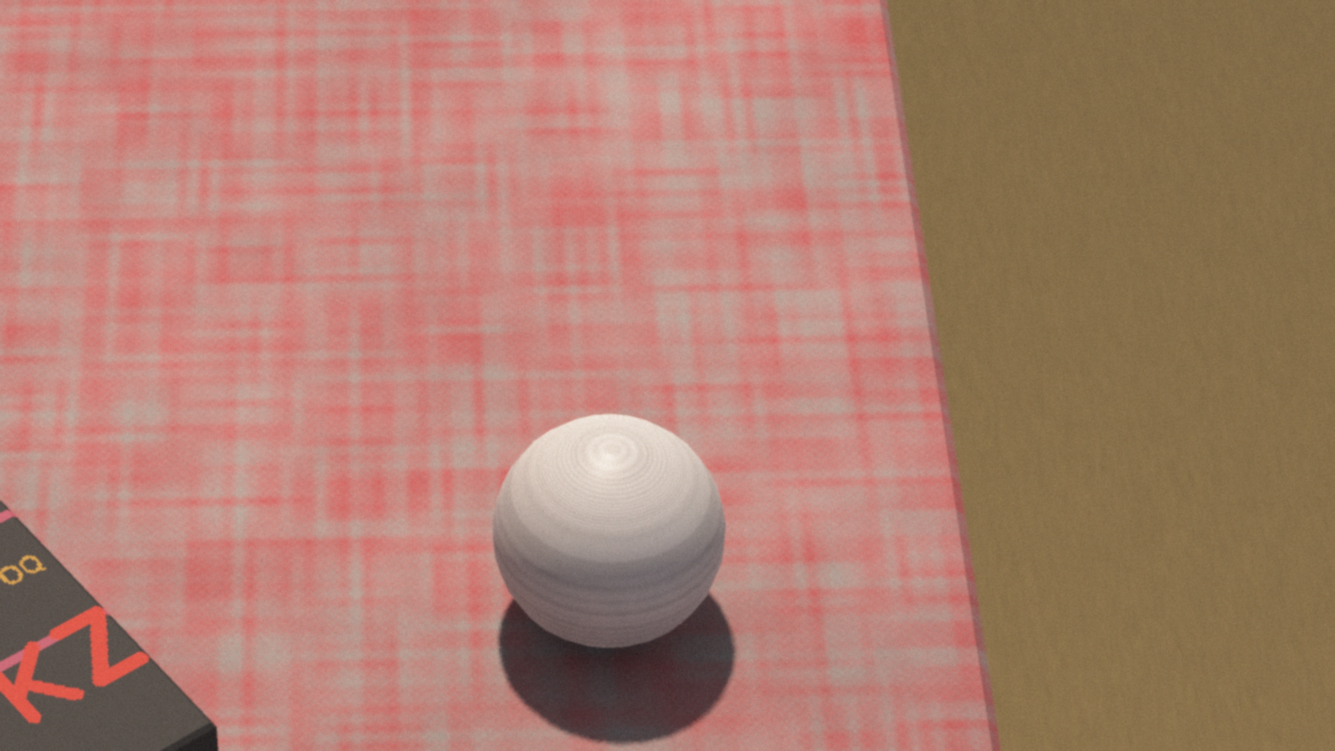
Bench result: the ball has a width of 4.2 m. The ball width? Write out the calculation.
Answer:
4.2 m can't be right, so I'll go by the picture.
Depth ≈ 73.6 cm
Endpoints: (505, 479), (712, 583)
Size in the image = √((712 - 505)² + (583 - 479)²) = 232 px
Focal length ≈ 4060 px
Physical size = depth · size in the image / focal length = 73.6 · 232 / 4060 = 4.2 cm
